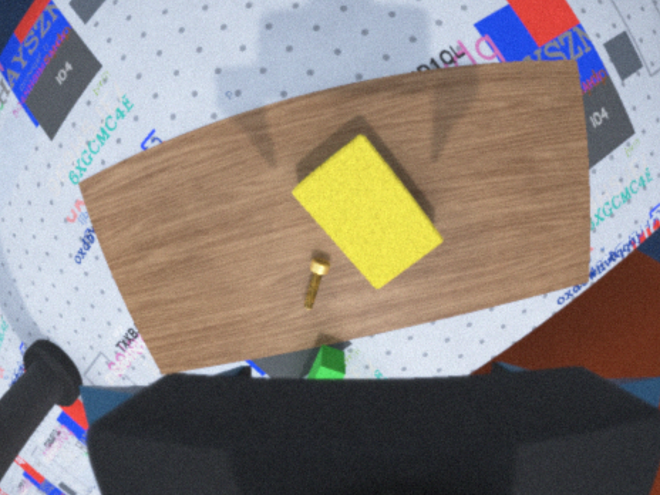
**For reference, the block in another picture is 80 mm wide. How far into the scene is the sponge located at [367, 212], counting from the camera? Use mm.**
Its depth is about 253 mm.

